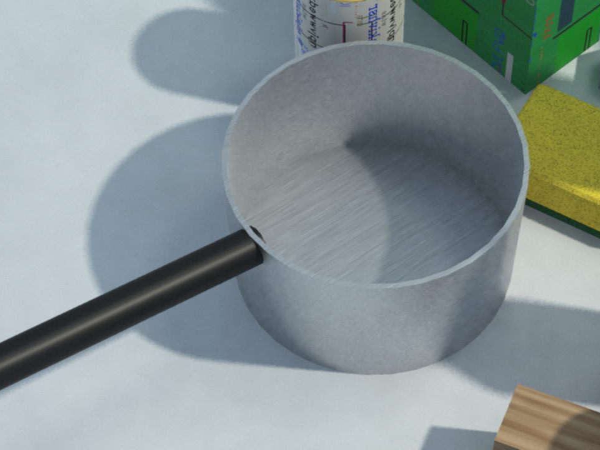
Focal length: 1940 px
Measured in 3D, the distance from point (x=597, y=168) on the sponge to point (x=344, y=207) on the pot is 15.2 cm.
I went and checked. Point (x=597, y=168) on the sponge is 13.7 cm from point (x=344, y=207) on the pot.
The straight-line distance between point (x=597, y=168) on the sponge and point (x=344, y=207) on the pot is 13.7 cm.
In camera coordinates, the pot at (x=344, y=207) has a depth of 105 cm.
